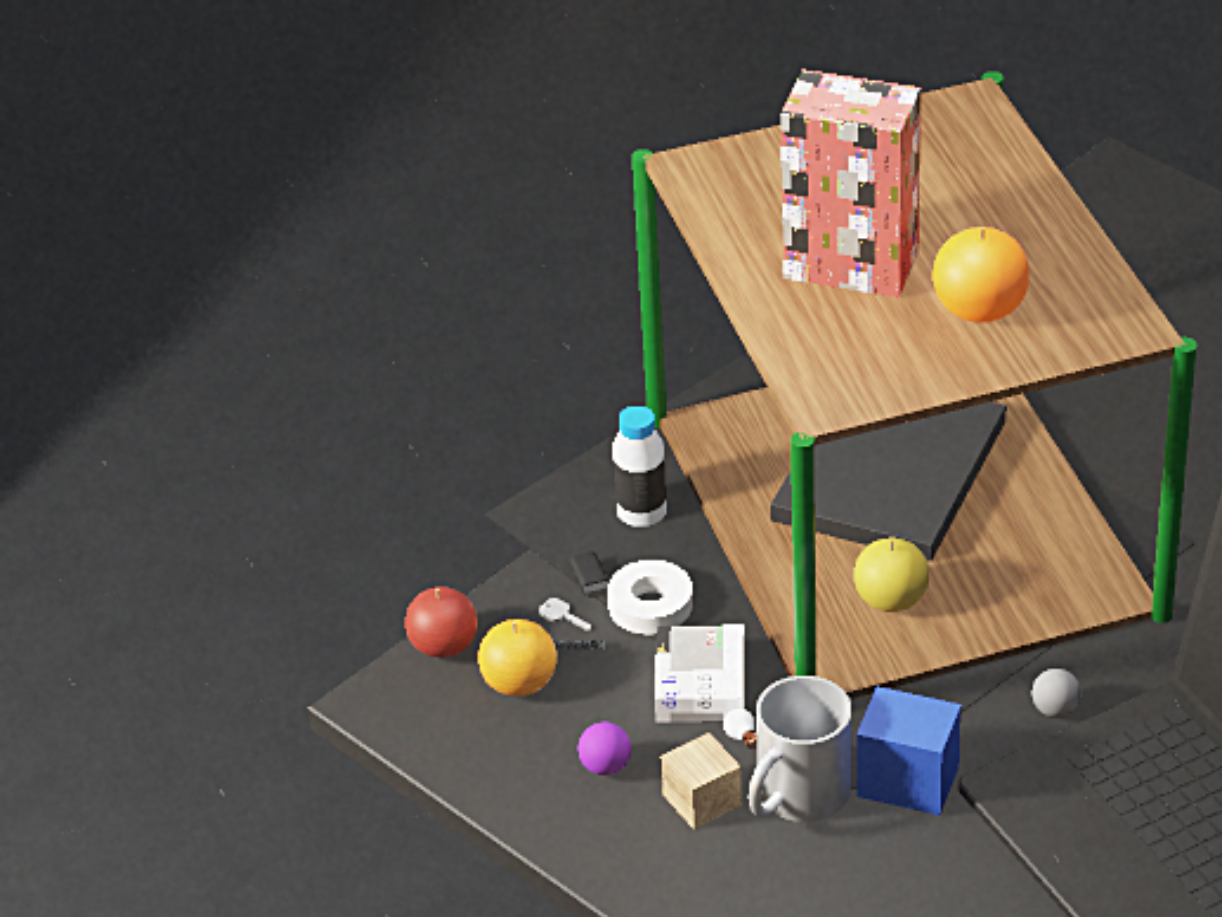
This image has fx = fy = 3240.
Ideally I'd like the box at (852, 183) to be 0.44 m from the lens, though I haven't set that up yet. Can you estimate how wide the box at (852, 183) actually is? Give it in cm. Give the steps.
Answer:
Distance ≈ 254.5 cm
Endpoints: (784, 183), (919, 185)
Size in the image = √((919 − 784)² + (185 − 183)²) = 135 px
Physical size = distance × size in the image / focal length = 254.5 × 135 / 3240 = 10.6 cm
